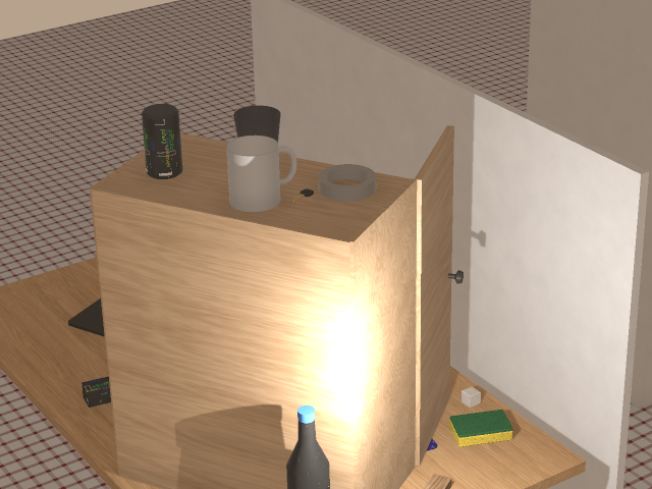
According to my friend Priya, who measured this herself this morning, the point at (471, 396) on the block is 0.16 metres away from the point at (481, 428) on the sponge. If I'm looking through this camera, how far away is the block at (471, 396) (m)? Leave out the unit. 4.37
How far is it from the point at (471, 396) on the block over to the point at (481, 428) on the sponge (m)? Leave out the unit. 0.16
